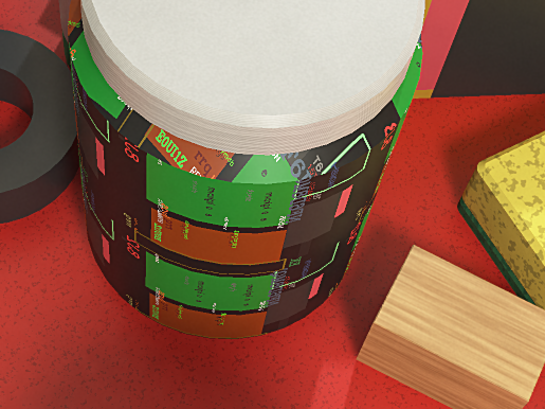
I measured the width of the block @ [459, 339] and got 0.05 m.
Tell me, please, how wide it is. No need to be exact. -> 0.05 m.
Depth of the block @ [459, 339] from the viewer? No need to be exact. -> 0.33 m.
